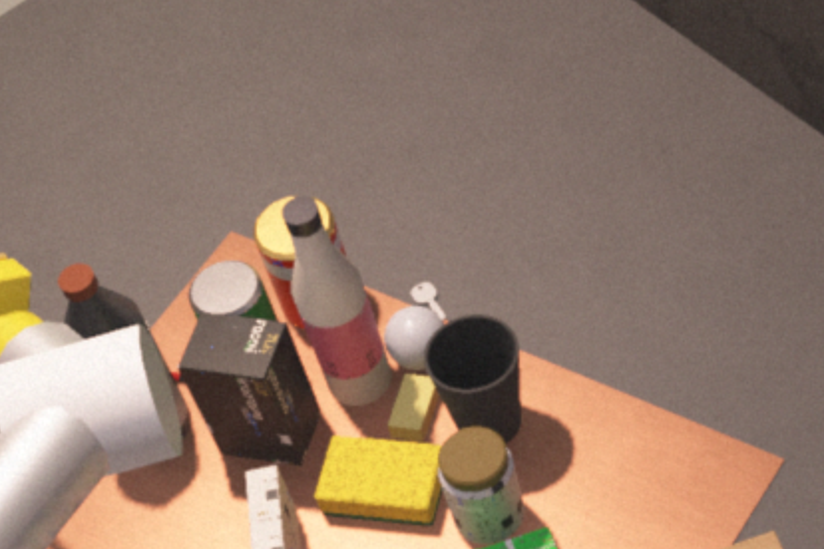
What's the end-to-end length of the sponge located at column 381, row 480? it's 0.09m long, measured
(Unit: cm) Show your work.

True size = 9.0 cm (your figure)
Answer: 9.0 cm
